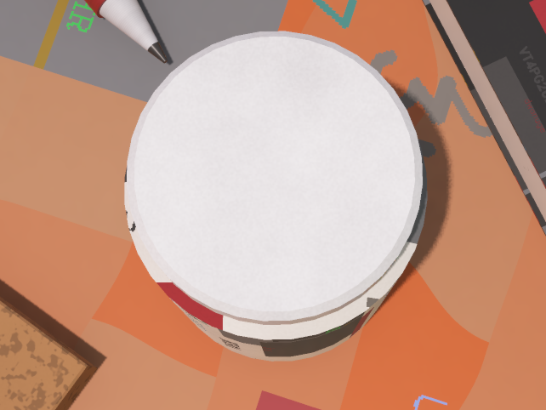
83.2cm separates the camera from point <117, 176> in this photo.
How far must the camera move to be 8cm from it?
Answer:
That comes to 75.2cm.
